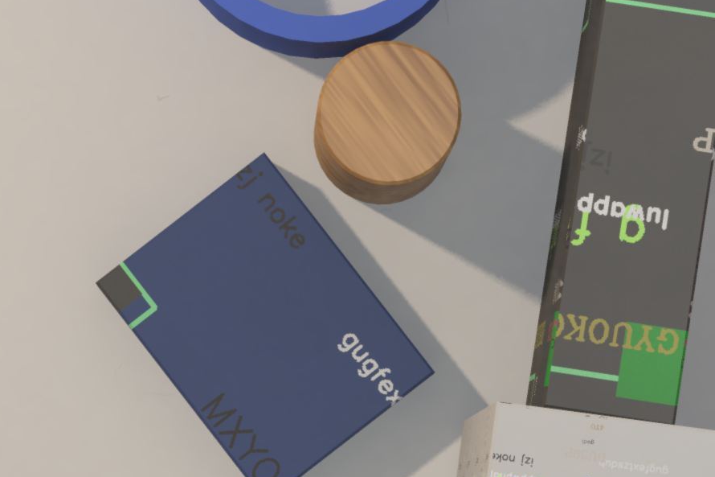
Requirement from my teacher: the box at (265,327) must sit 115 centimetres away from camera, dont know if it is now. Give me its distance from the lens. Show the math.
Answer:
True span ≈ 8.1 cm
Opposite edges: (179, 217), (350, 438)
Span in the image = √((350 − 179)² + (438 − 217)²) = 279 px
Focal length ≈ 5020 px
Depth = focal length × true span ÷ span in the image = 5020 × 8.1 ÷ 279 = 145.7 cm
